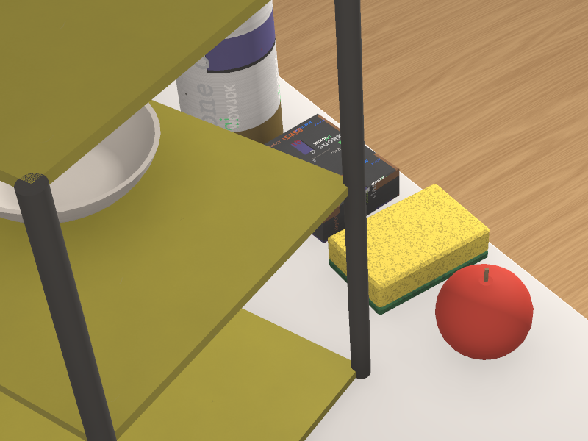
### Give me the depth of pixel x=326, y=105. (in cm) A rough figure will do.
About 243 cm from the camera.

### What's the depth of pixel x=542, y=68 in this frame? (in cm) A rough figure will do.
It's roughly 248 cm from the lens.

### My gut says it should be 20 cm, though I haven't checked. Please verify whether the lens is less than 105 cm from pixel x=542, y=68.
no

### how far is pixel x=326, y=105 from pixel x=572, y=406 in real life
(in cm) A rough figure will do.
~172 cm

